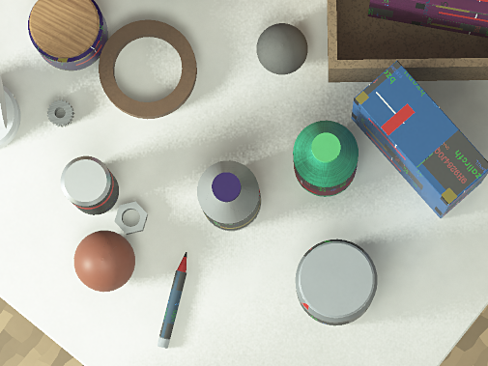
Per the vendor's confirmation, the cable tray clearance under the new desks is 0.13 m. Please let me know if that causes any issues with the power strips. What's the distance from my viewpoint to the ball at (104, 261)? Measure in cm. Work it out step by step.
Real size: about 6.5 cm
Opposite edges: (82, 282), (125, 239)
Apparent size = sqrt((125 - 82)^2 + (282 - 239)^2) = 61 px
Focal length: about 2770 px
Distance from the camera = focal length * real size / apparent size = 2770 * 6.5 / 61 = 295.2 cm
